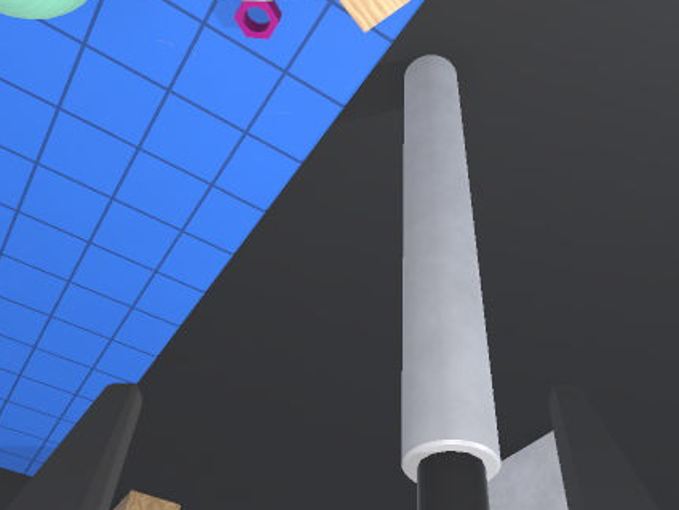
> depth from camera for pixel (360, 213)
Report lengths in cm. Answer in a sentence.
The range from the camera to pixel (360, 213) is 132 cm.
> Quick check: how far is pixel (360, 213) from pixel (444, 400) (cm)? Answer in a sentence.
From pixel (360, 213) to pixel (444, 400) it is 76.4 cm.
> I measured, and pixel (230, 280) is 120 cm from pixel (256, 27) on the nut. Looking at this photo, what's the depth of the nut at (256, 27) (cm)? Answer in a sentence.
Relative to the camera, the nut at (256, 27) sits at a depth of 32.6 cm.
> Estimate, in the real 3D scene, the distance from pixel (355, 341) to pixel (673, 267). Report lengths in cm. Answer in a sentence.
The 3D distance between pixel (355, 341) and pixel (673, 267) comes to 75.1 cm.
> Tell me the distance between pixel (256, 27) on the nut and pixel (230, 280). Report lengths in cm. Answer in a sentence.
Between pixel (256, 27) on the nut and pixel (230, 280), the distance is 120 cm.
